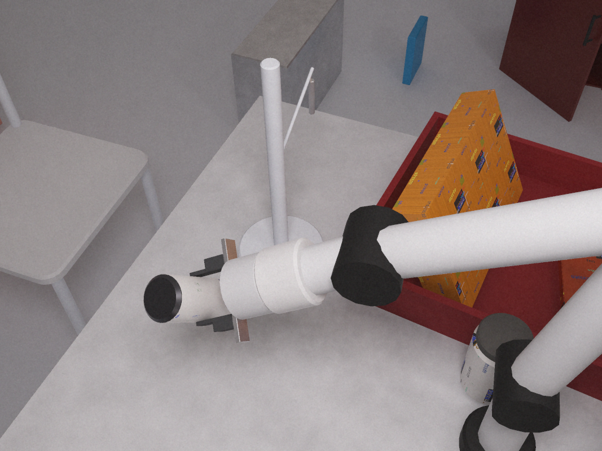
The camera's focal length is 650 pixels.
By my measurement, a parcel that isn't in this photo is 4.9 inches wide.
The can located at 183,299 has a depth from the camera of 27.6 inches.
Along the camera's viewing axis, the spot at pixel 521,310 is 39.2 inches out.
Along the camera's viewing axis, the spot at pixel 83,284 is 77.2 inches out.
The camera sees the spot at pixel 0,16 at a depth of 116.8 inches.
